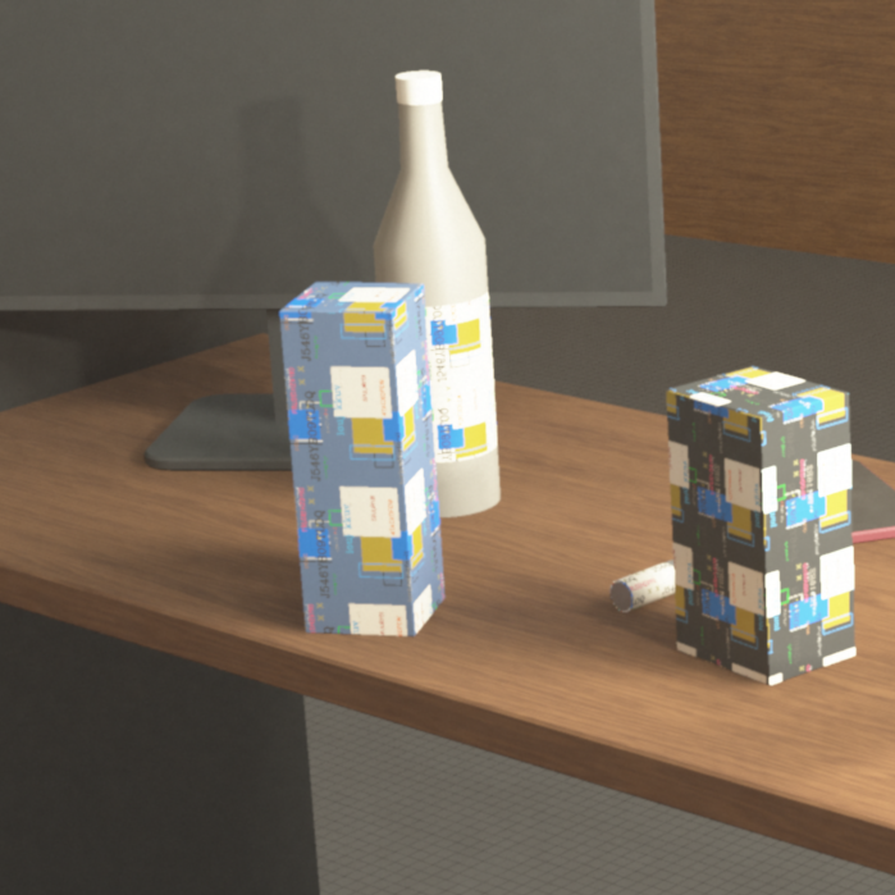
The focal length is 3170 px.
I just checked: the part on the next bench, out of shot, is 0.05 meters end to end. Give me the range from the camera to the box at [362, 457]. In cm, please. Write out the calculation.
Actual span ≈ 21.7 cm
Edge pixels: (350, 283), (374, 633)
Span in the image = √((374 − 350)² + (633 − 283)²) = 351 px
Distance = focal length × actual span / span in the image = 3170 × 21.7 / 351 = 196.0 cm
